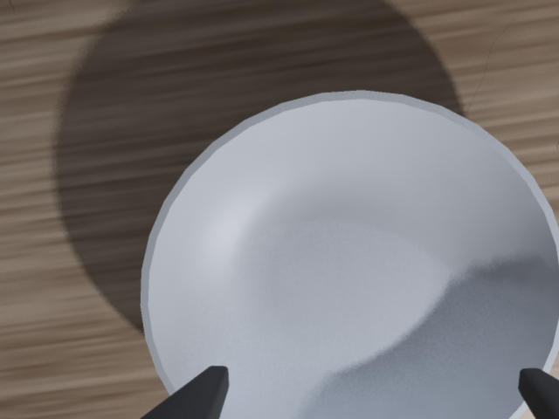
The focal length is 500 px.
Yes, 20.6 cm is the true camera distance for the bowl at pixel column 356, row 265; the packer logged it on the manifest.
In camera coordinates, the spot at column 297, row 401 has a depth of 21.4 cm.
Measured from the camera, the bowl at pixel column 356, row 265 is 20.6 cm away.
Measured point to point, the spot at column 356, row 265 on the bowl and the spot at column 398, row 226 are 2.4 cm apart.
